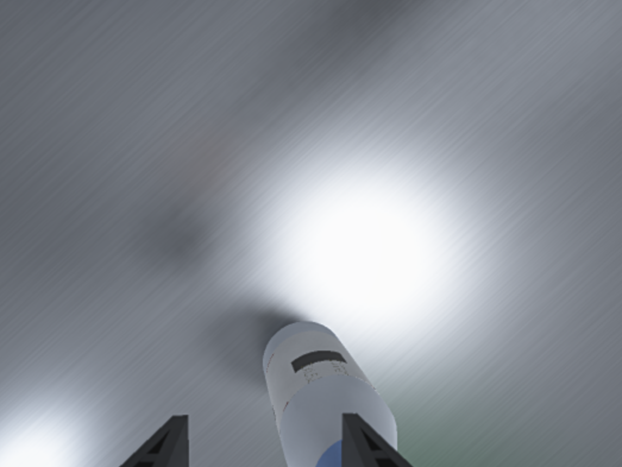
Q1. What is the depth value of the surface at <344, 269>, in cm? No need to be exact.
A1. Roughly 24 centimetres

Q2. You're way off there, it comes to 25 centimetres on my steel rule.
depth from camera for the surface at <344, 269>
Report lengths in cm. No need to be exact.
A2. 25 centimetres

